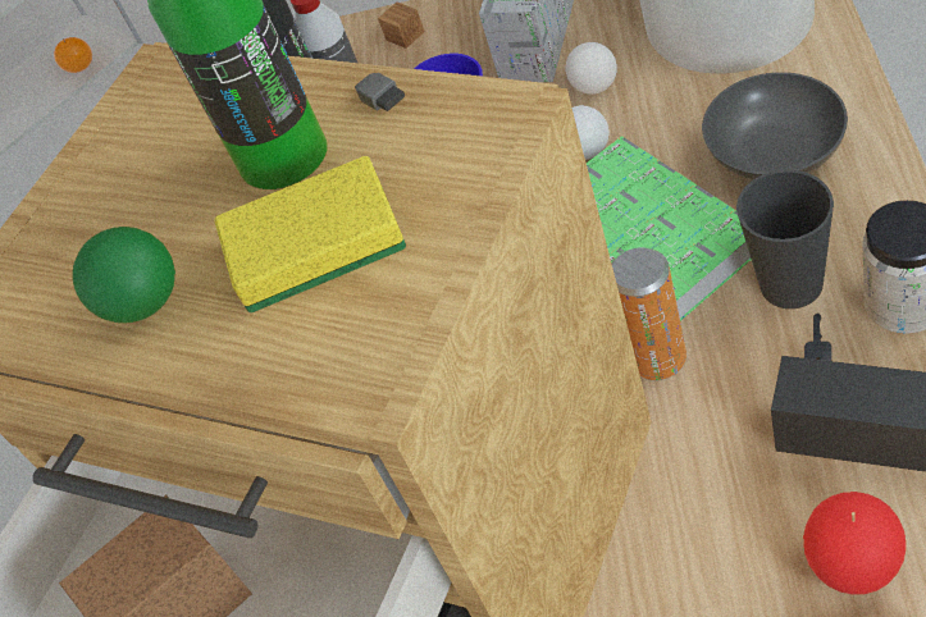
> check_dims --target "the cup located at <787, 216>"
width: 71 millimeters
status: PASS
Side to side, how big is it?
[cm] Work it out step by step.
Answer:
True span ≈ 7.1 cm (your figure)
Answer: 7.1 cm
